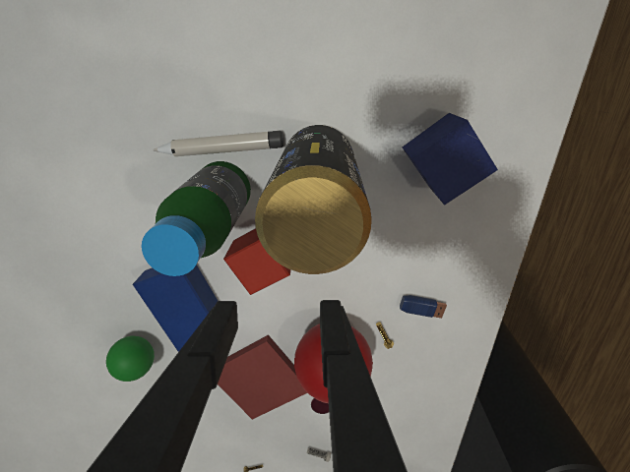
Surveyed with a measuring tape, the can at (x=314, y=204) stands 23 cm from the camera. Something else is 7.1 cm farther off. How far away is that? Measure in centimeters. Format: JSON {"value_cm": 30.1}
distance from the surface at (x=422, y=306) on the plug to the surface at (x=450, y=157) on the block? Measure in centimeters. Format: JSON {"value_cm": 19}
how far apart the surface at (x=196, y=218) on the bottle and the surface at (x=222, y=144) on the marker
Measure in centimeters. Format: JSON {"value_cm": 12}
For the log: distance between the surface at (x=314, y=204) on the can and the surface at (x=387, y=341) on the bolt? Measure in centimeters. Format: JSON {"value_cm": 31.1}
